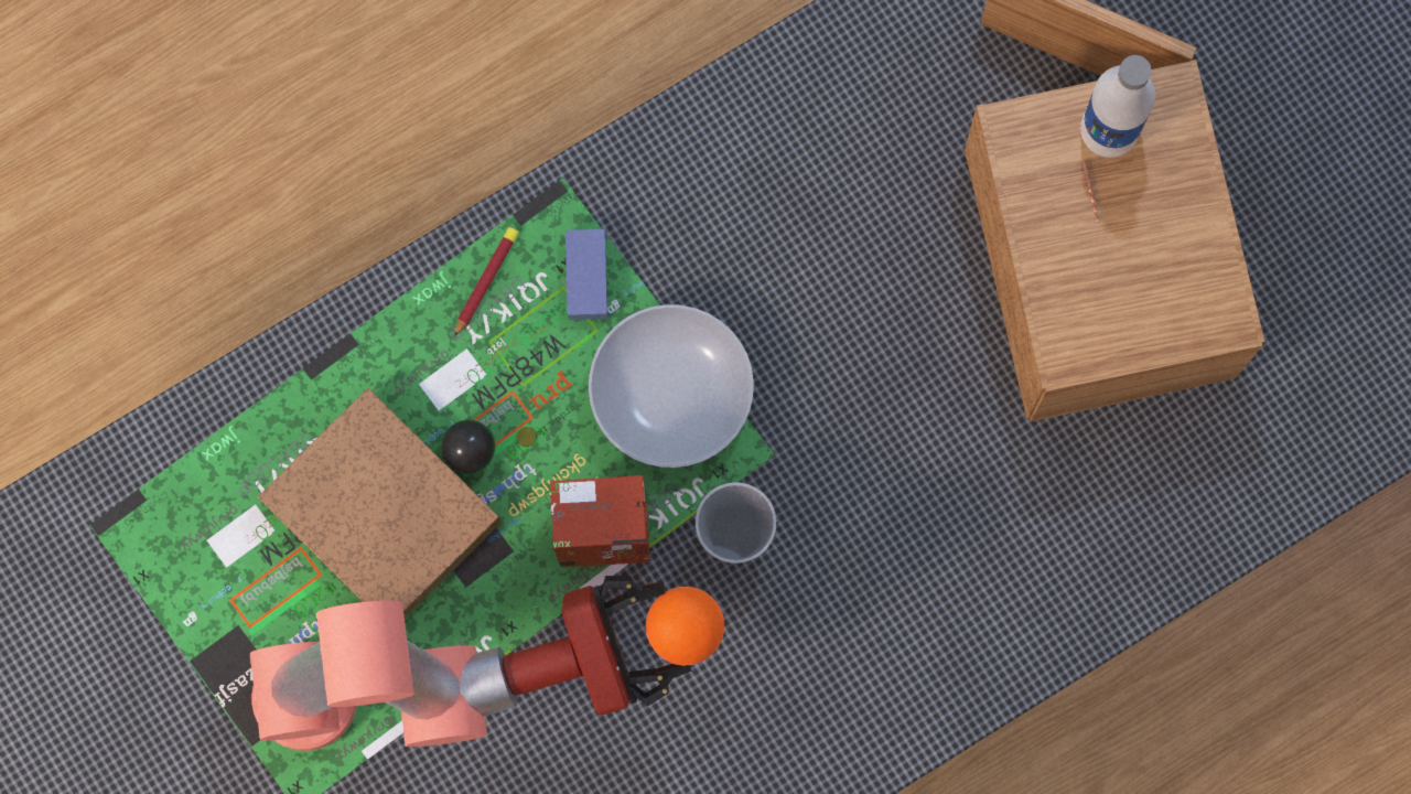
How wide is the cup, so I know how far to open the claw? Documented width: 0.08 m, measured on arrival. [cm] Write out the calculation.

Actual span ≈ 8.0 cm (given)
No estimate is needed, so the answer is 8.0 cm.
